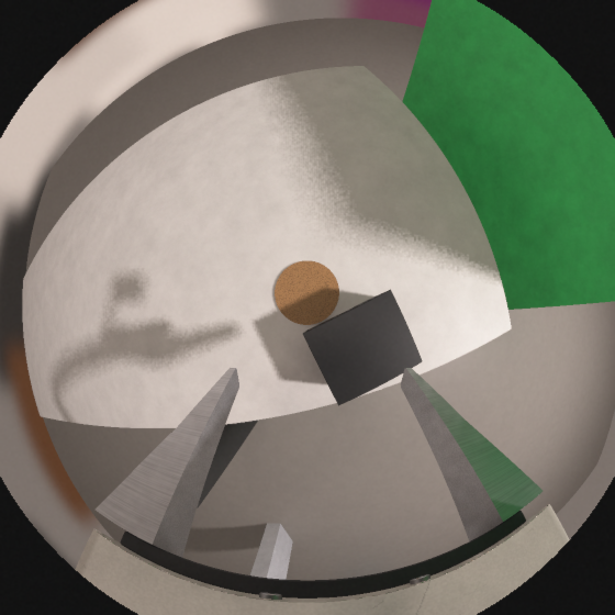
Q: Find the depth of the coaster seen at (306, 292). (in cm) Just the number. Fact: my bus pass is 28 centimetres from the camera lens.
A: 29.3
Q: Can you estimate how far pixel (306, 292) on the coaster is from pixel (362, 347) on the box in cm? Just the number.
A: 11.4
